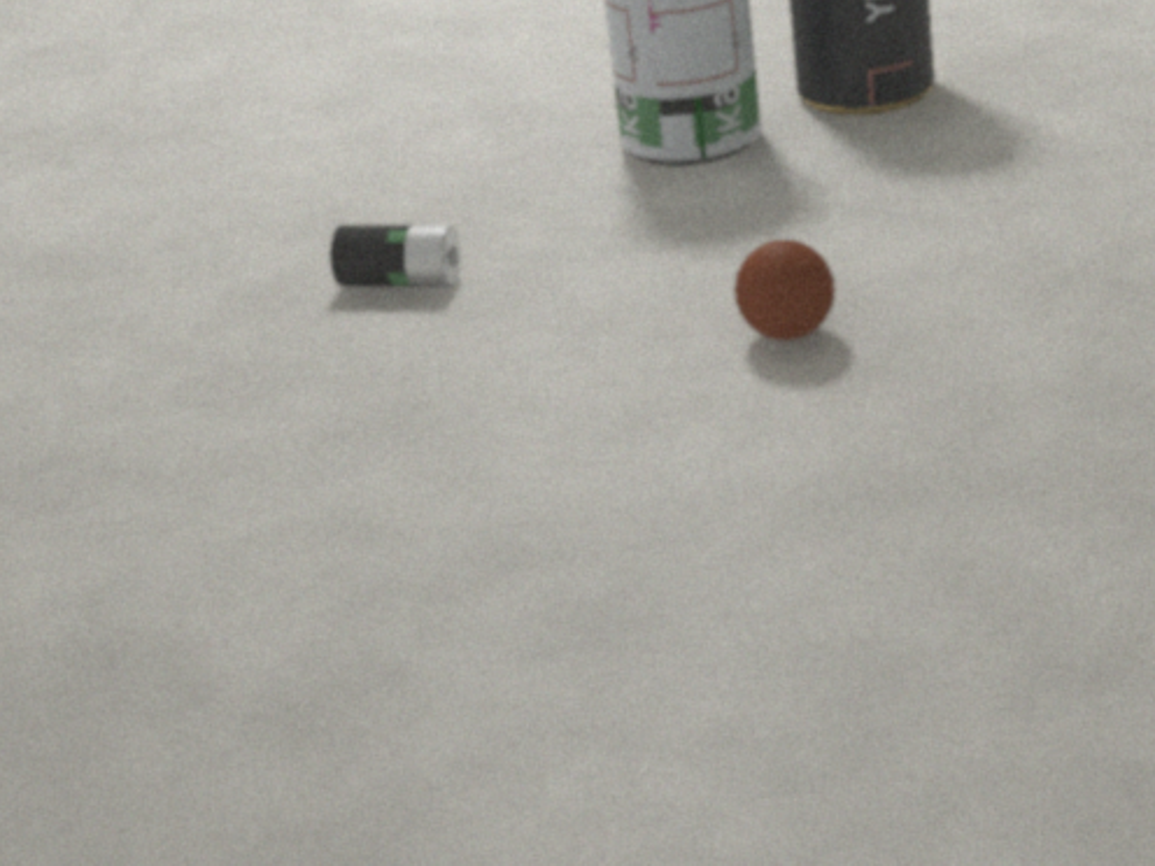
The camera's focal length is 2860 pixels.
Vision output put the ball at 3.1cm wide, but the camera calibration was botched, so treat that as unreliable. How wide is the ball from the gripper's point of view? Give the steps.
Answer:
Distance ≈ 110.9 cm
Edge pixels: (734, 289), (834, 289)
Size in pixels = 834 − 734 = 100 px
Actual size = distance × size in pixels / focal length = 110.9 × 100 / 2860 = 3.9 cm
